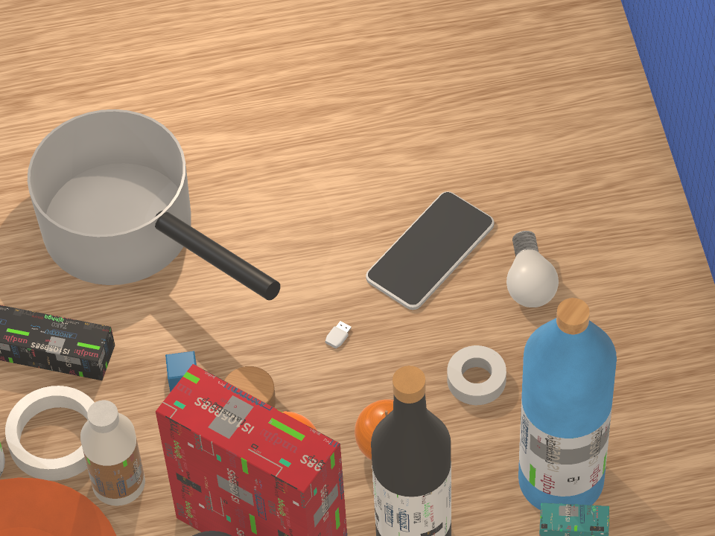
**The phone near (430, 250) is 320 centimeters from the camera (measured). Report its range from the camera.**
320 centimeters

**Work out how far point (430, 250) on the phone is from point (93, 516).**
57 centimeters

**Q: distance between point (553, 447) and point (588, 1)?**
83 centimeters

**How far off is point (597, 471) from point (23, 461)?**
70 centimeters

